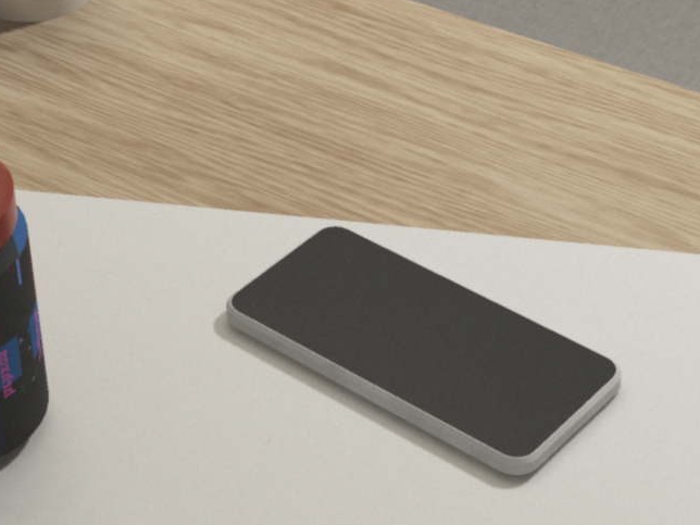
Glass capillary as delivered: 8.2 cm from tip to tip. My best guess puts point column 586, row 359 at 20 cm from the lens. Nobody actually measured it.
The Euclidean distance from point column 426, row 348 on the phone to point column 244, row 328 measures 7 cm.
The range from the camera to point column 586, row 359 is 75.9 cm.
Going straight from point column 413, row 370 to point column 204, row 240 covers 11.8 cm.
